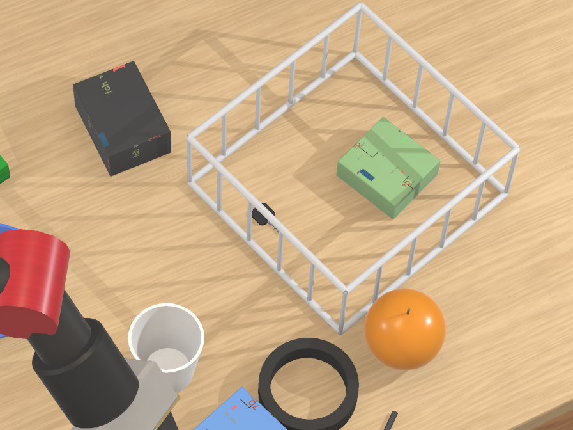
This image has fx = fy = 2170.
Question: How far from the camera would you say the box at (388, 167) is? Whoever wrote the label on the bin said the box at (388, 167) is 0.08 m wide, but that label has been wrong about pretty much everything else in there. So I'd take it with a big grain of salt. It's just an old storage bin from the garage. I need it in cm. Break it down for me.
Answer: True span ~ 8.3 cm
Edge pixels: (356, 143), (419, 192)
Span in the image = sqrt((419 - 356)**2 + (192 - 143)**2) = 80 px
Depth = focal length * true span / span in the image = 2170 * 8.3 / 80 = 225.1 cm
